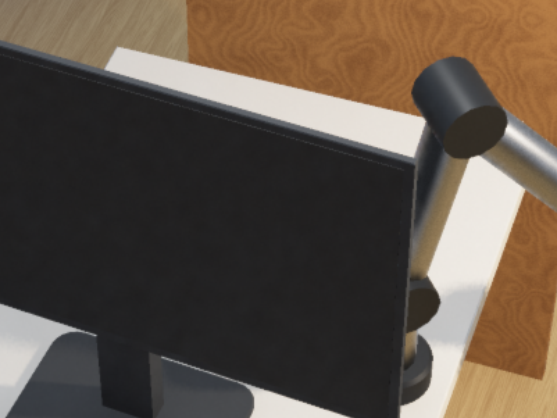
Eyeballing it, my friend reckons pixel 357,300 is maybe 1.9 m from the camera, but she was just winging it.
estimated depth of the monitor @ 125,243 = 1.89 m
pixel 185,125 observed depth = 1.75 m
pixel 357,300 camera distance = 1.82 m
